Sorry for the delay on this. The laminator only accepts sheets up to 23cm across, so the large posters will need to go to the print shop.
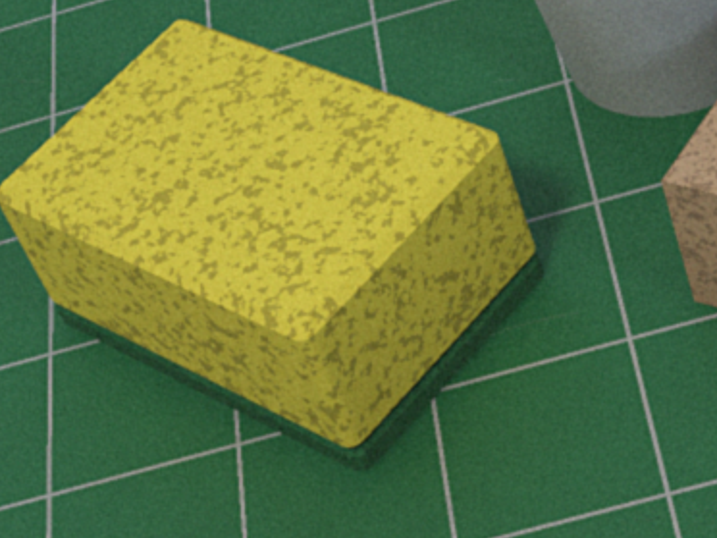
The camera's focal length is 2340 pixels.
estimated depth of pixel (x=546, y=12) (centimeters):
47
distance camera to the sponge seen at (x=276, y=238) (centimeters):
42
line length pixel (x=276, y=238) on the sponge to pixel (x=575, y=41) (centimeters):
8
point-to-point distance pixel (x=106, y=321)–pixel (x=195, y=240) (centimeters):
4
